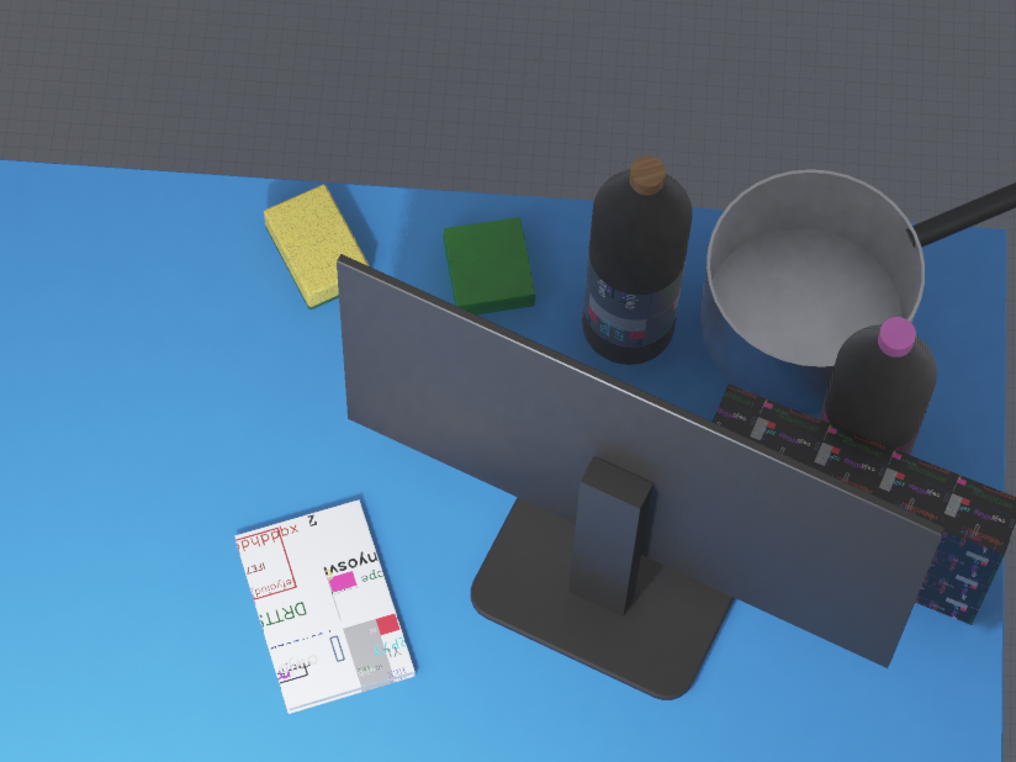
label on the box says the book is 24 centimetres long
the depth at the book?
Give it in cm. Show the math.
Actual span: about 24.0 cm (as stated)
Edge pixels: (298, 518), (352, 694)
Span in the image = sqrt((352 - 298)^2 + (694 - 518)^2) = 184 px
Focal length: about 3160 px
Distance = focal length * actual span / span in the image = 3160 * 24.0 / 184 = 412.2 cm
